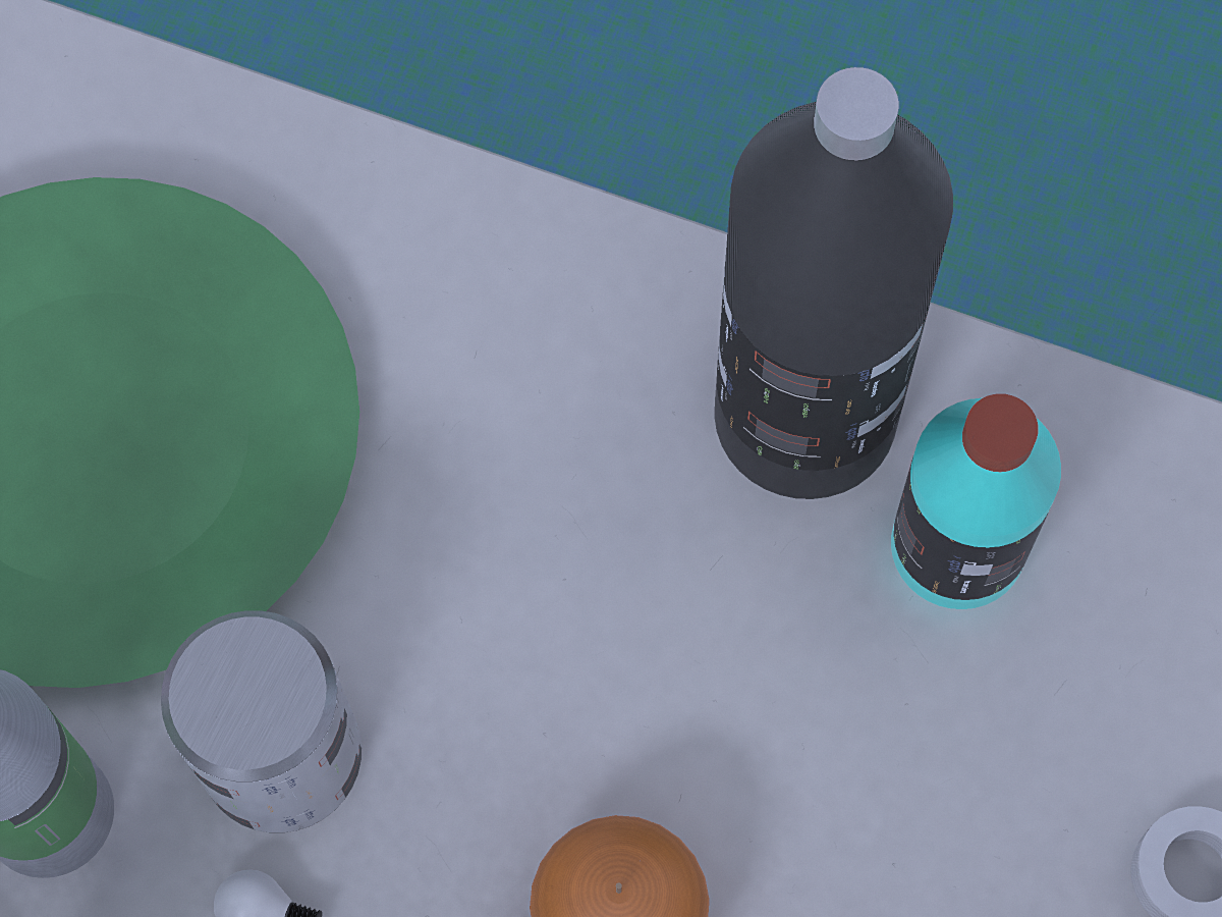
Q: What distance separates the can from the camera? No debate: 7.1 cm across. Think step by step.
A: Real span ~ 7.1 cm, as given
Opposite edges: (185, 761), (340, 683)
Apparent span = sqrt((340 - 185)**2 + (761 - 683)**2) = 174 px
Focal length ~ 2560 px
Depth = focal length * real span / apparent span = 2560 * 7.1 / 174 = 104.5 cm
